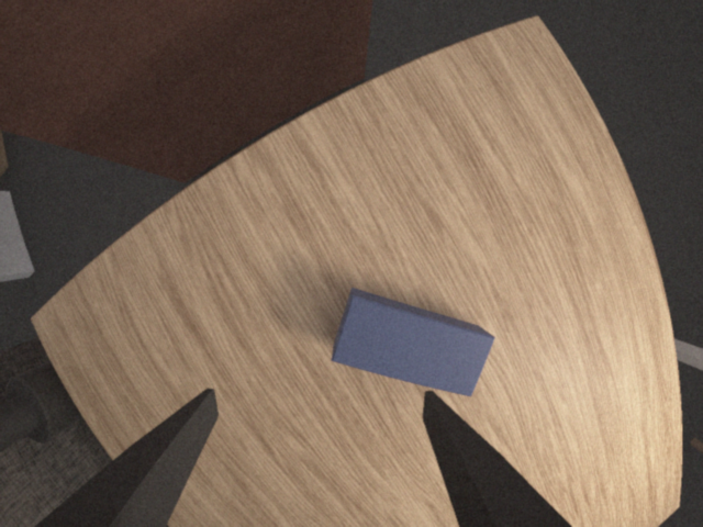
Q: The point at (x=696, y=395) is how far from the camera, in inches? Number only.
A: 44.7
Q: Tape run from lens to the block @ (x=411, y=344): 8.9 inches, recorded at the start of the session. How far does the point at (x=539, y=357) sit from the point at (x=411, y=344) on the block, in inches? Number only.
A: 5.1
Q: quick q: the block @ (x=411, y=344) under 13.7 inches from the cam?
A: yes
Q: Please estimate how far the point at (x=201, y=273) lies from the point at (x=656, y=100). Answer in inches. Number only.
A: 64.1
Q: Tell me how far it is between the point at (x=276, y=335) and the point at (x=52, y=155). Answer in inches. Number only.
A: 51.8
